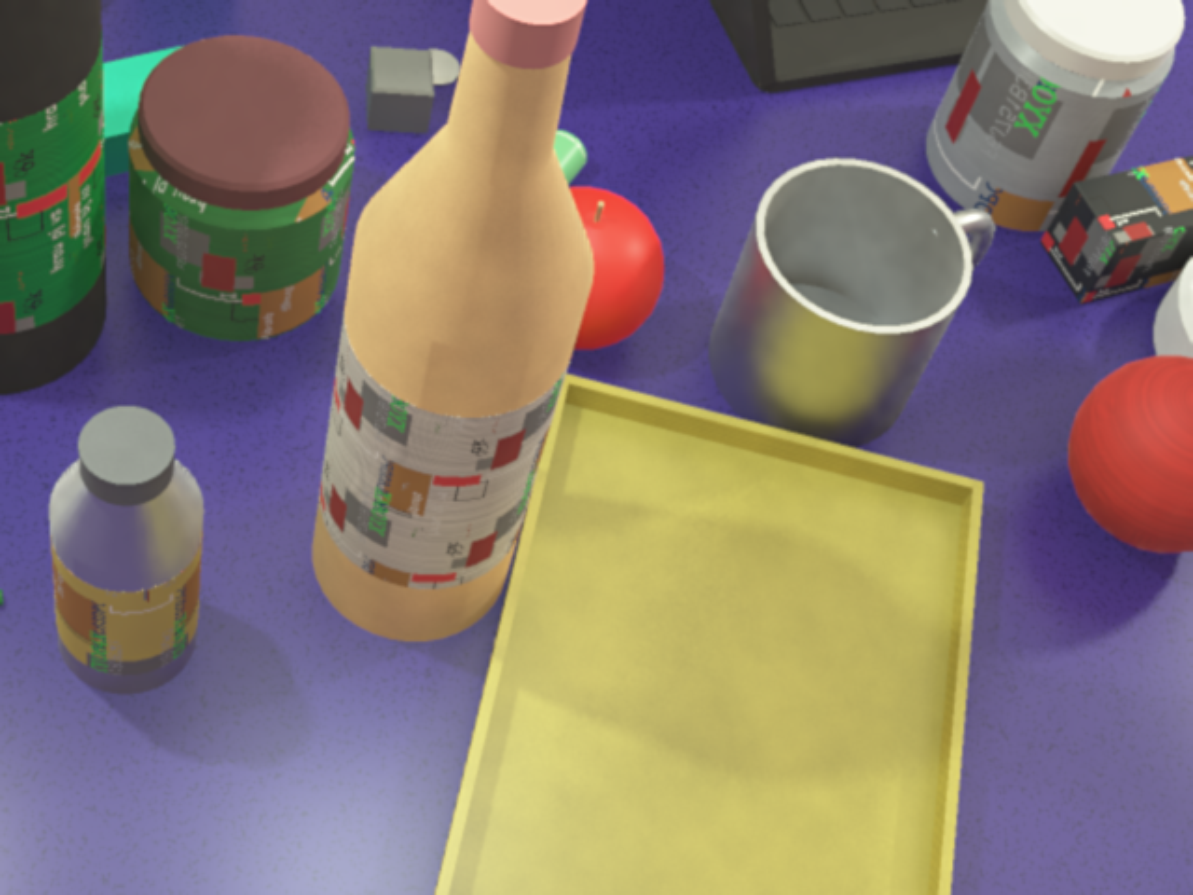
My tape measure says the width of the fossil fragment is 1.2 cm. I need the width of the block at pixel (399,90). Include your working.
Depth ≈ 89.6 cm
Edges: (365, 88), (432, 92)
Apparent size = √((432 − 365)² + (92 − 88)²) = 67 px
Focal length ≈ 2050 px
Actual size = depth × apparent size / focal length = 89.6 × 67 / 2050 = 2.9 cm
